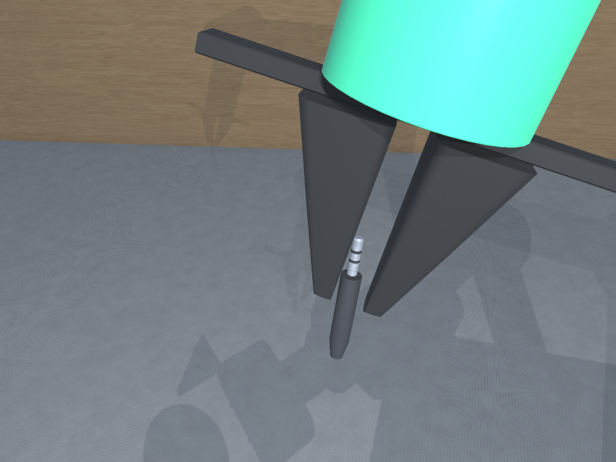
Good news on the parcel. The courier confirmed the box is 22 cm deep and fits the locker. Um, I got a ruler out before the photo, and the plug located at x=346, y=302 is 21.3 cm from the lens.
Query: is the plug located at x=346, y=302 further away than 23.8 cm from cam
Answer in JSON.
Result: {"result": false}
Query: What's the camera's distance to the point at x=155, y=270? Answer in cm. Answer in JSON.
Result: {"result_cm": 257.5}
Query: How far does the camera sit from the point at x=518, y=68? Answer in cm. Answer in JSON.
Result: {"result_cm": 14}
